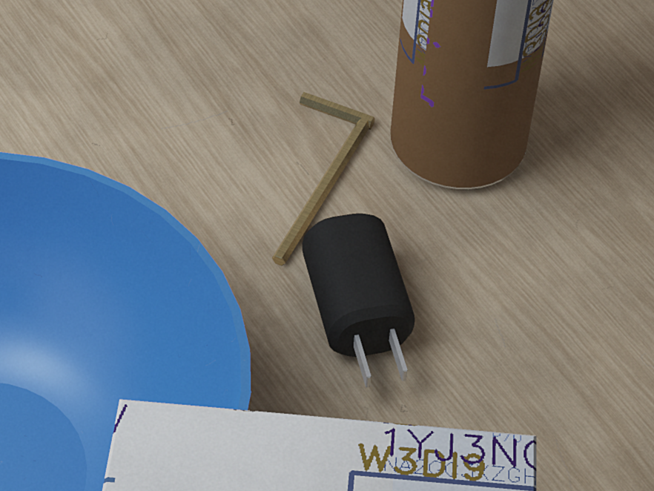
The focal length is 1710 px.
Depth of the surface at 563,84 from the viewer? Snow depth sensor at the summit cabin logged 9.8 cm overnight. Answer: 69.3 cm.
